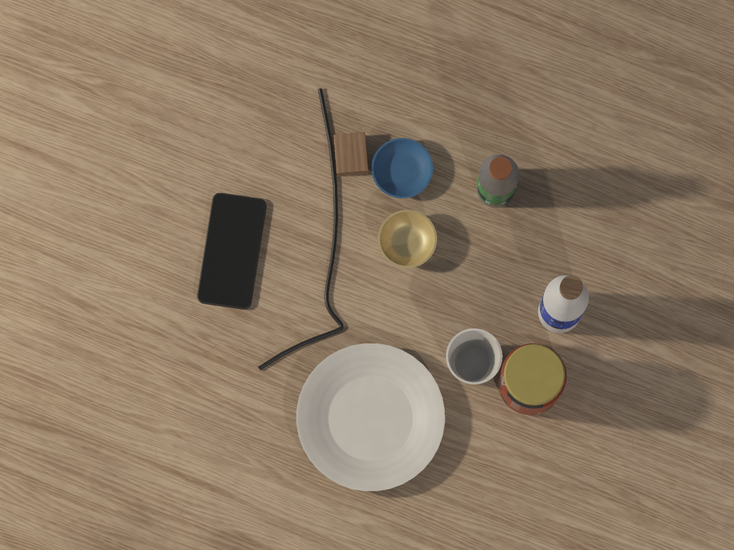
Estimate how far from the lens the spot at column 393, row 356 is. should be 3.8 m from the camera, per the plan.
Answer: 3.45 m
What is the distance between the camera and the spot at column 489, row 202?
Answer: 3.48 m
